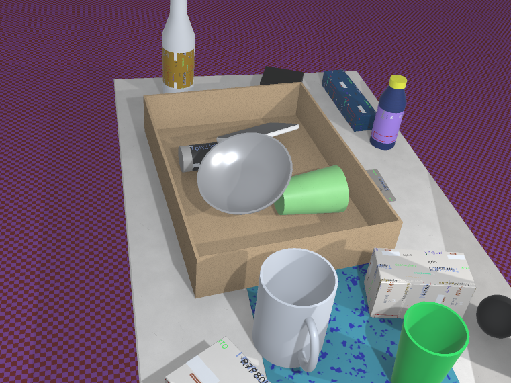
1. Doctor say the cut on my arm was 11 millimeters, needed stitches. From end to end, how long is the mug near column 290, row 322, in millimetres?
143 millimeters
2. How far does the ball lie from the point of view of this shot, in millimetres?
758 millimeters
